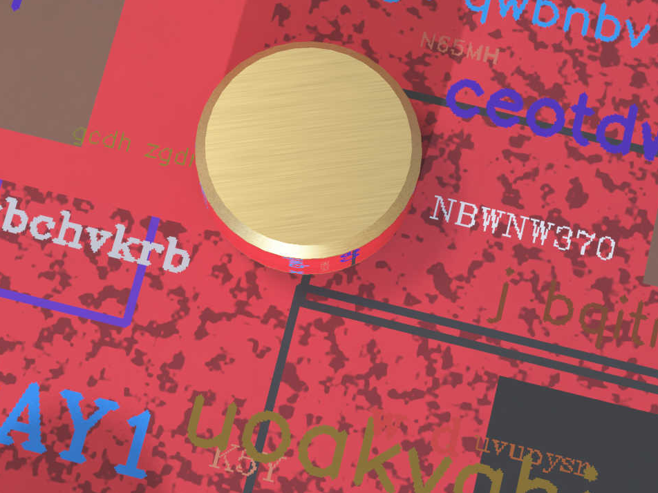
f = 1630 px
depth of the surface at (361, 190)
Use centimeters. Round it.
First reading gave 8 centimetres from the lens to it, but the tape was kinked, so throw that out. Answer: Approximately 60 centimetres
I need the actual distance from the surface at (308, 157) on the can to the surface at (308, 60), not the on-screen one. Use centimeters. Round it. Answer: Approximately 4 centimetres
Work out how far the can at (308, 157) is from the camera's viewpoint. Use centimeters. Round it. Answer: Approximately 60 centimetres
